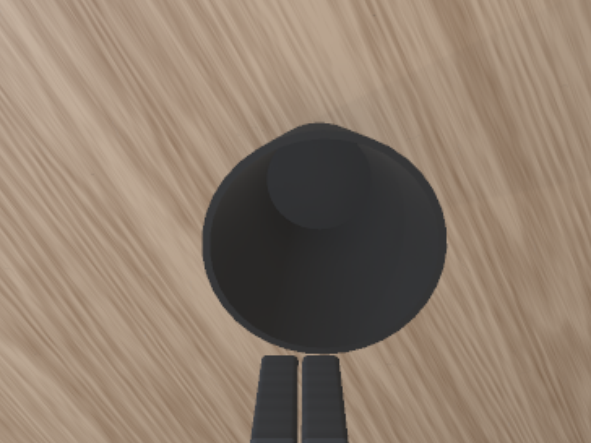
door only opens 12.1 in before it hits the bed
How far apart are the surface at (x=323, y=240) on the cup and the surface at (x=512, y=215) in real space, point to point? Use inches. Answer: Roughly 4.3 in.
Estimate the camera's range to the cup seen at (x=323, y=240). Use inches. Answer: Roughly 10 in.
